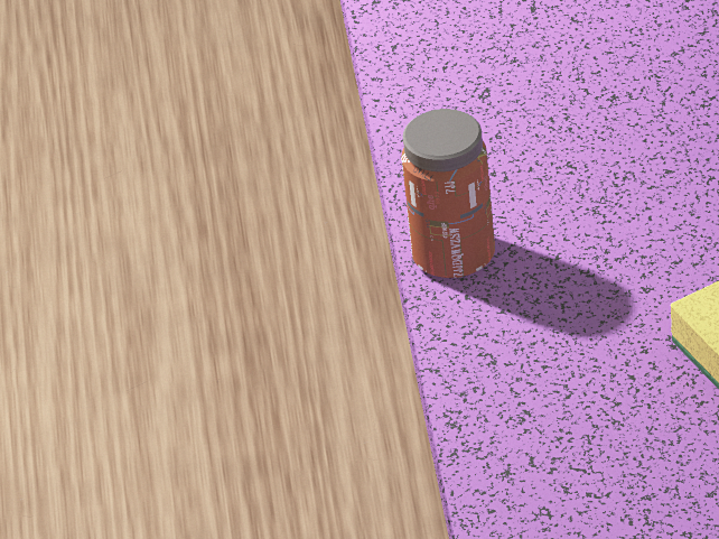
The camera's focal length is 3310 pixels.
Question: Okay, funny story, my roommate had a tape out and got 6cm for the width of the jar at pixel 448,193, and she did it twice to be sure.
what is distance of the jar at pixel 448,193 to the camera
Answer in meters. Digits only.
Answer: 2.33

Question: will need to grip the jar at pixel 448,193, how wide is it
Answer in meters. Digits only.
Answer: 0.06

